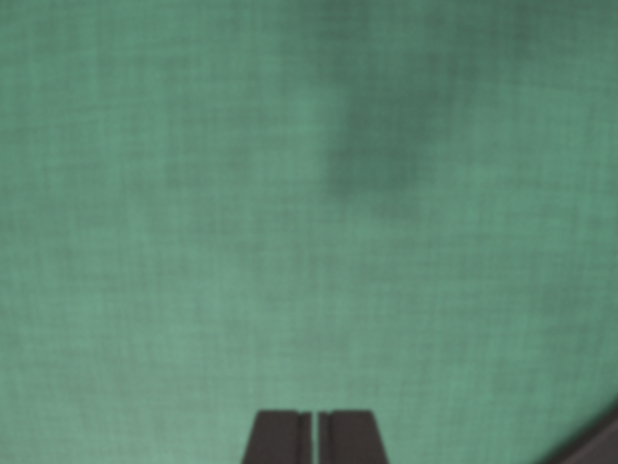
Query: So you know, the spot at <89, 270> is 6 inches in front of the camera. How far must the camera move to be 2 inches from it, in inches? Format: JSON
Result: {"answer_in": 4}
